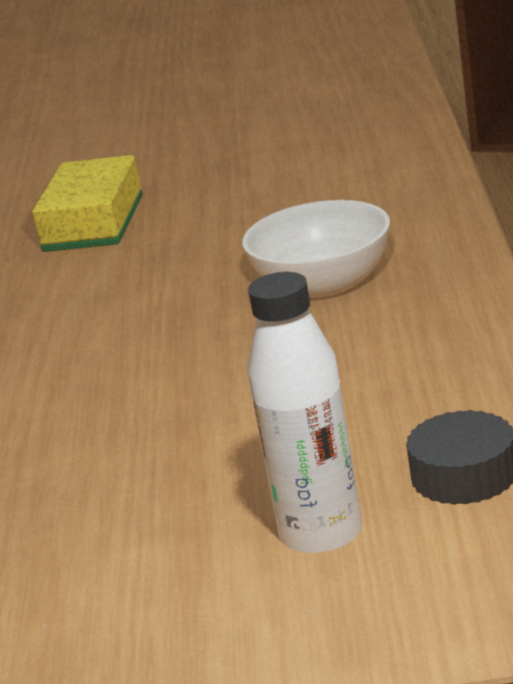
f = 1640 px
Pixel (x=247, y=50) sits 1692 mm from the camera.
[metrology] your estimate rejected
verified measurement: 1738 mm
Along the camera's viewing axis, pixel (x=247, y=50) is 1738 mm out.
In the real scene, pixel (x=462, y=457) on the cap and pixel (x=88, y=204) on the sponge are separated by 506 mm, point to point.
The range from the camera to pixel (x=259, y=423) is 877 mm.
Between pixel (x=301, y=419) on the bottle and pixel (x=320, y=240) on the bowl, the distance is 388 mm.
